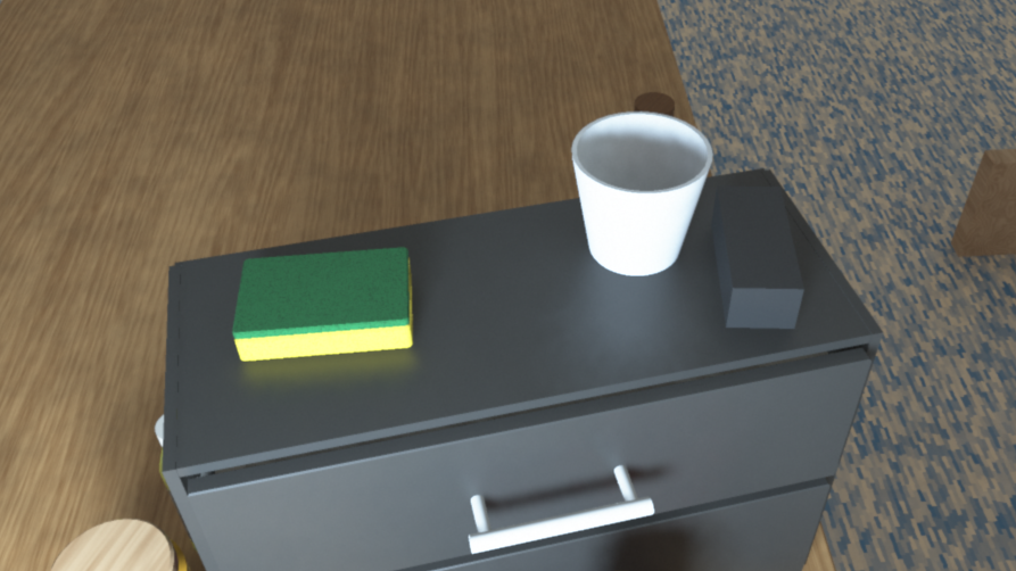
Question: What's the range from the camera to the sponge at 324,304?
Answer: 60 cm.

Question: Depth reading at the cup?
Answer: 67.1 cm.

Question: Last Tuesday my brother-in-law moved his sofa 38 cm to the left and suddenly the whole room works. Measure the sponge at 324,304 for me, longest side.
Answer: 10.5 cm.

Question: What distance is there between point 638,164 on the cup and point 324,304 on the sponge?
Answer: 23 cm.

